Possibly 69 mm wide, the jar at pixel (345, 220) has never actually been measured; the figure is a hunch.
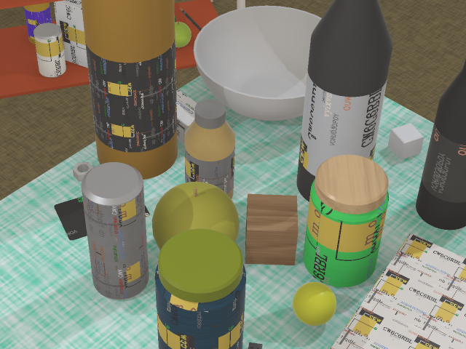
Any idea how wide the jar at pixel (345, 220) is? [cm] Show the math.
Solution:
Depth ≈ 84.8 cm
Edge pixels: (308, 213), (382, 228)
Size in pixels = √((382 - 308)² + (228 - 213)²) = 76 px
Focal length ≈ 930 px
True size = depth × size in pixels / focal length = 84.8 × 76 / 930 = 6.9 cm
